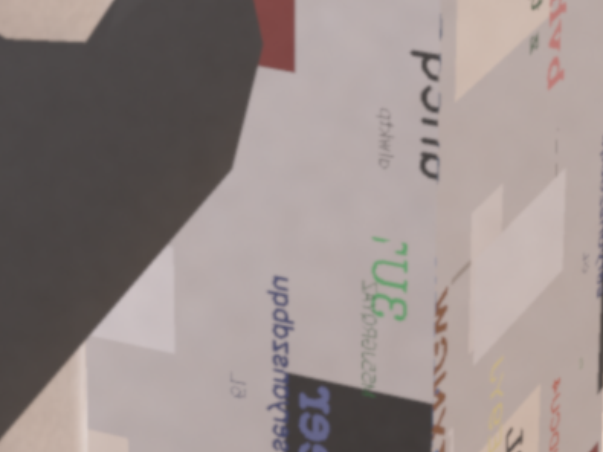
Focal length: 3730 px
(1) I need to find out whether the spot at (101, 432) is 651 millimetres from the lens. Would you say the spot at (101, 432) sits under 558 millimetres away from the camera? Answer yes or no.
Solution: yes
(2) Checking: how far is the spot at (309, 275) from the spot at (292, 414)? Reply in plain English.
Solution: As the crow flies, the spot at (309, 275) to the spot at (292, 414) is 20 millimetres.
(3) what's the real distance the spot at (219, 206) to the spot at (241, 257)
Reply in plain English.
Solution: As the crow flies, the spot at (219, 206) to the spot at (241, 257) is 7 millimetres.
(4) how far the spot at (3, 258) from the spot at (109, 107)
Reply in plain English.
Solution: The distance from the spot at (3, 258) to the spot at (109, 107) is 25 millimetres.
